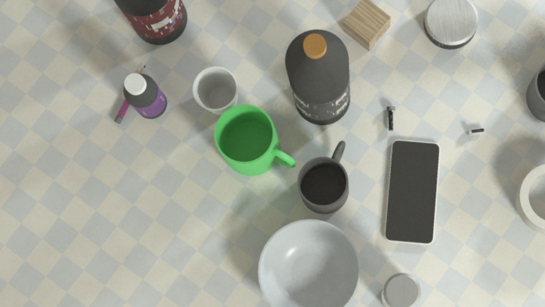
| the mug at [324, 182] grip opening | 0.08 metres. |
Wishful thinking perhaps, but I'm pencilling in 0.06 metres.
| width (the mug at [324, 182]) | 0.08 metres. |
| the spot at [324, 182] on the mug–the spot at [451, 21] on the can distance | 0.32 metres. |
